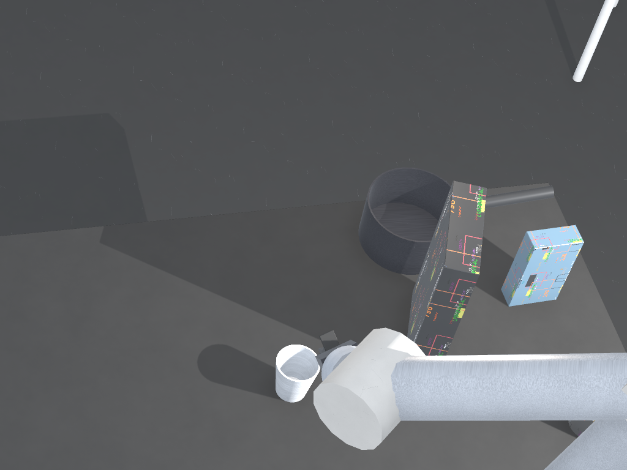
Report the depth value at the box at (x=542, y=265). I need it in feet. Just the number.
8.6
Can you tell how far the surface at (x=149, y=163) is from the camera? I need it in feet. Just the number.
13.2
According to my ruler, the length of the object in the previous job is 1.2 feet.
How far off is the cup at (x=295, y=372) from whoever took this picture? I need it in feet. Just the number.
8.2
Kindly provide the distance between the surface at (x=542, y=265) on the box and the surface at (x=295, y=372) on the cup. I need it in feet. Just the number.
1.5
